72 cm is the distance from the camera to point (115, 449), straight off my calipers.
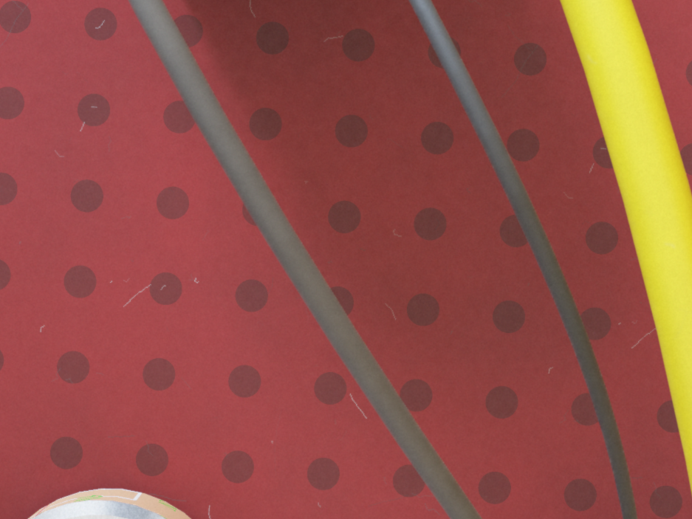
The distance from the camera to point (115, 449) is 72 cm.
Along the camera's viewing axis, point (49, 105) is 72 cm out.
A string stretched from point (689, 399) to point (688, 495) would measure 34 cm.
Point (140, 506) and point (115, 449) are 4 cm apart.
